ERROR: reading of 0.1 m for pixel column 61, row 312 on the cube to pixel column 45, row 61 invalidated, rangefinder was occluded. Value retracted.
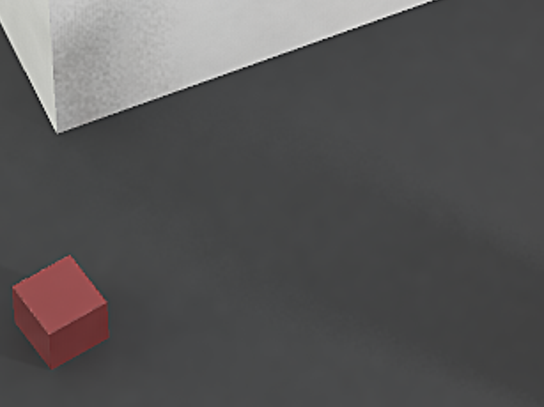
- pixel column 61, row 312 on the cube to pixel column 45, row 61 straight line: 0.17 m
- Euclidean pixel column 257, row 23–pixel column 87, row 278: 0.21 m
